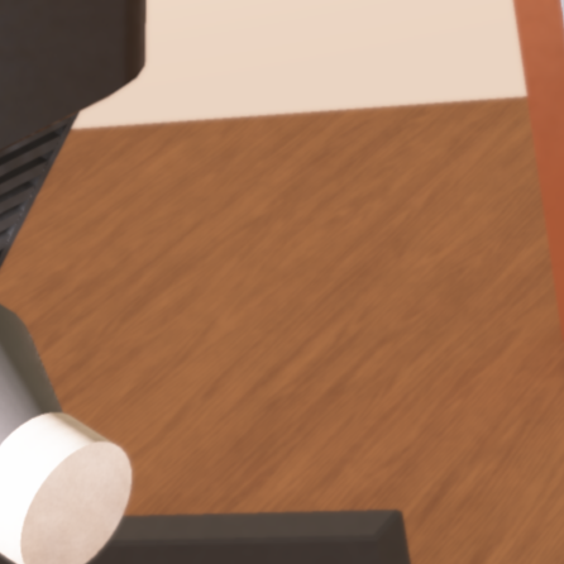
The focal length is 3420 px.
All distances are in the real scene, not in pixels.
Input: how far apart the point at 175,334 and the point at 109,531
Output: Approx. 149.1 inches
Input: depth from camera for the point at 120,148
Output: Approx. 217.7 inches
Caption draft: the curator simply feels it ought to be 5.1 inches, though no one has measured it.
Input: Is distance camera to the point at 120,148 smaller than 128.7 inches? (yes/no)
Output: No
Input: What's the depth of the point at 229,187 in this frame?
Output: Approx. 203.3 inches
